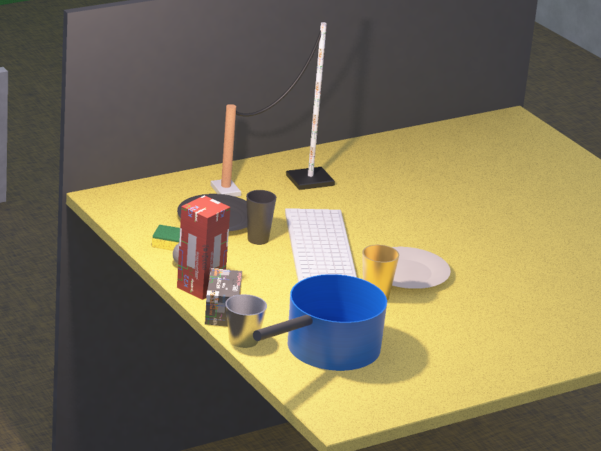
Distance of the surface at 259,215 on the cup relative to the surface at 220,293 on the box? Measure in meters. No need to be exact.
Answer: 0.4 m
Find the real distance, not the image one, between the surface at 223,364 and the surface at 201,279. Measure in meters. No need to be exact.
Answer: 0.9 m
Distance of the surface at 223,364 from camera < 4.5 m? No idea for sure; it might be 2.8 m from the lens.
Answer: nope
